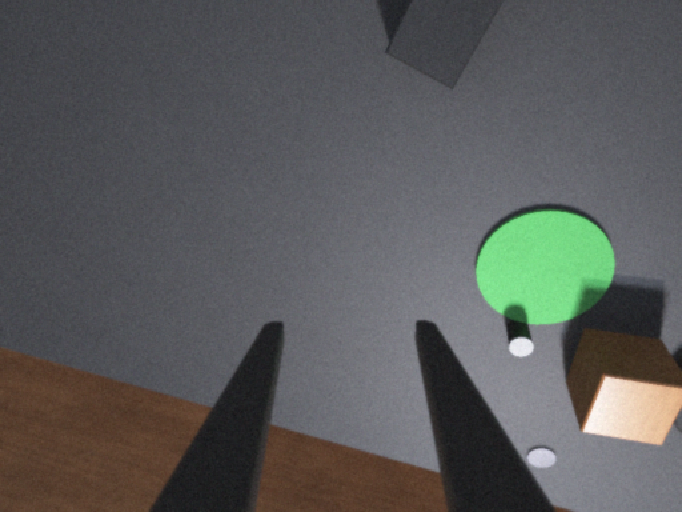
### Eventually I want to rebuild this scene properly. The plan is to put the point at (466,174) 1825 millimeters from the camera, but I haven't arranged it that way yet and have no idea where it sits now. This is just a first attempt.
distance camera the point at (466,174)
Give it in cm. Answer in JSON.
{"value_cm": 32.4}

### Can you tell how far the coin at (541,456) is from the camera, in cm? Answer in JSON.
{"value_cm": 42.3}

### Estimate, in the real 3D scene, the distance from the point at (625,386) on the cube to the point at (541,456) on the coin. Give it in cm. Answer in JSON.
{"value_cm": 14.1}

